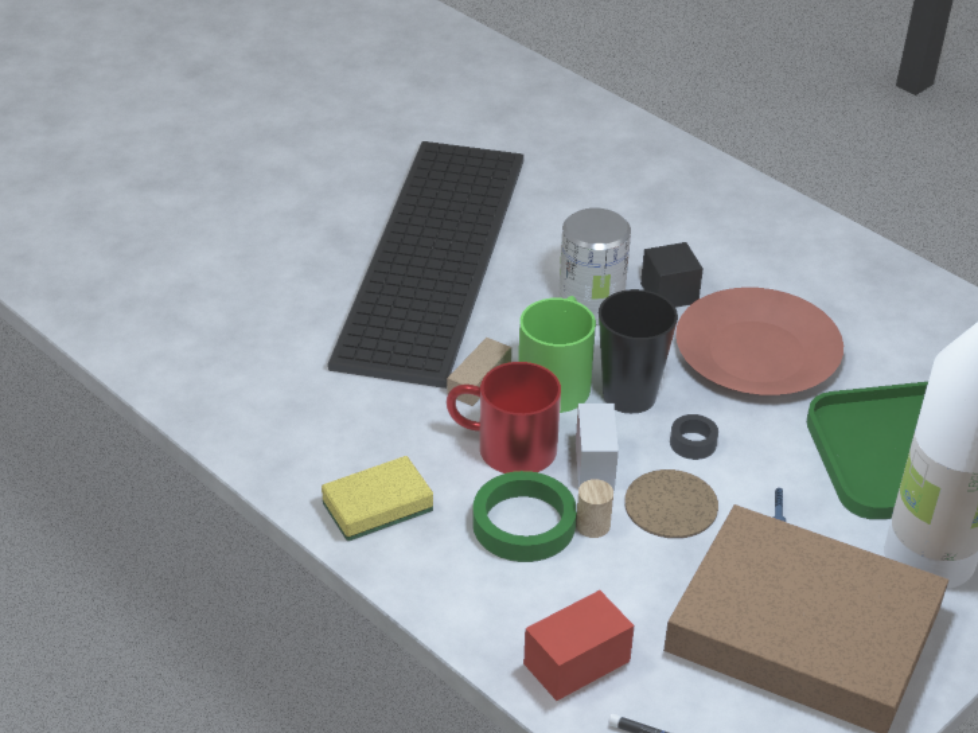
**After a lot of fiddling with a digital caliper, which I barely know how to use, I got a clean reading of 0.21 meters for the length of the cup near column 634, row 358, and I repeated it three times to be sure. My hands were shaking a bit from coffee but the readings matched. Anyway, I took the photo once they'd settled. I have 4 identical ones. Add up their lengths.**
0.84 meters

